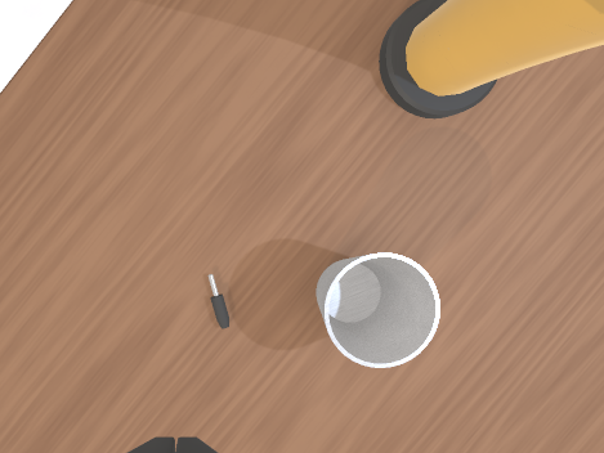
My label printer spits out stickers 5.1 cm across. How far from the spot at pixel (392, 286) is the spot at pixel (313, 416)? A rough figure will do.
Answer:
about 13 cm
